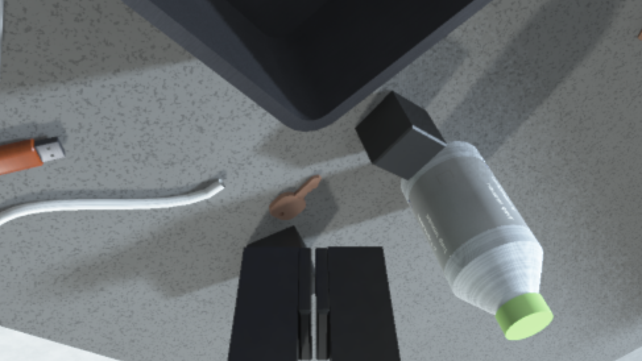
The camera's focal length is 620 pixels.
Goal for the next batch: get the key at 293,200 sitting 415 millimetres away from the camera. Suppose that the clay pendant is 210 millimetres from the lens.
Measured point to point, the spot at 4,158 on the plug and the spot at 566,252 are 490 millimetres apart.
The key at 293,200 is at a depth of 416 millimetres.
